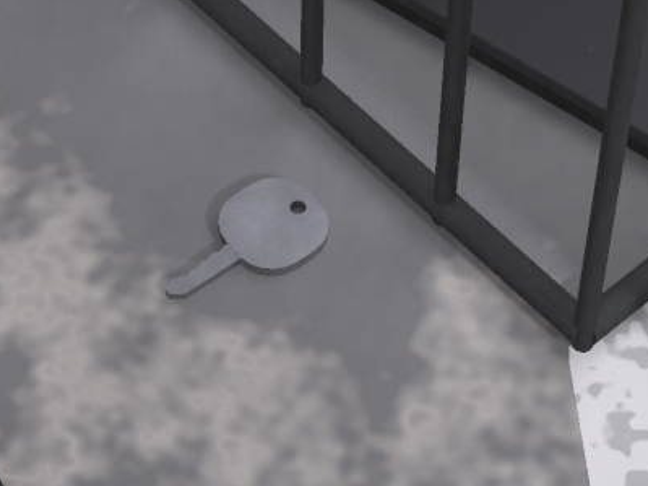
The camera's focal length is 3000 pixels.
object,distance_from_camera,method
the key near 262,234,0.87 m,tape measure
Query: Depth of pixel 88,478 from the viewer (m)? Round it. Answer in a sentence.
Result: The depth is 0.83 m.
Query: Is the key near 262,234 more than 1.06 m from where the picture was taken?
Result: no
